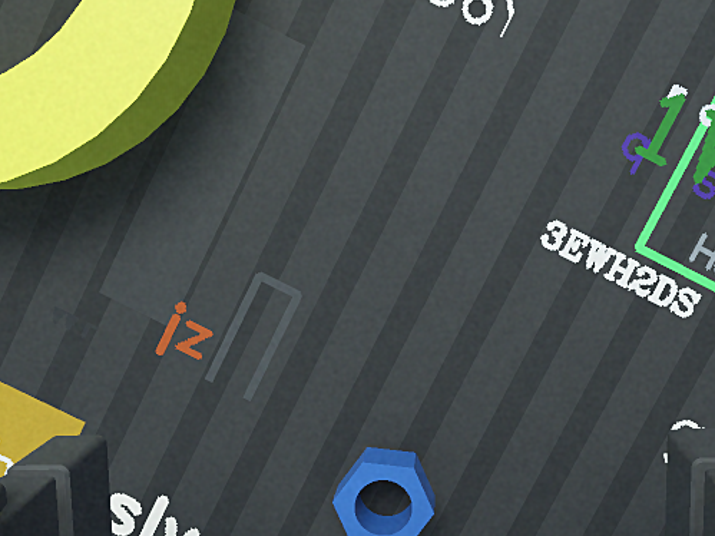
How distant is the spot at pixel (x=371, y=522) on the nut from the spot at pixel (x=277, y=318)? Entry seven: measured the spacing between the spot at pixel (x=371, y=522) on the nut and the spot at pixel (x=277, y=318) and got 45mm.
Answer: 45mm
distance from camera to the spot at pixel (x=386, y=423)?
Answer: 169mm
